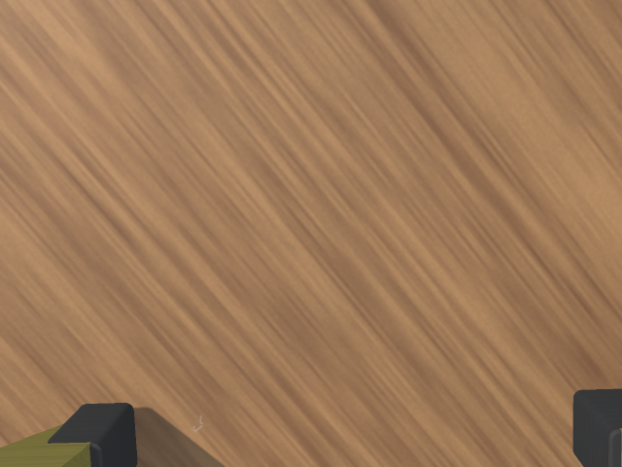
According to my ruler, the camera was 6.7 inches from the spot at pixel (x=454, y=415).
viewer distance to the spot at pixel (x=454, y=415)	6.7 inches
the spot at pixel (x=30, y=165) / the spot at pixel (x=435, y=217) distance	3.5 inches
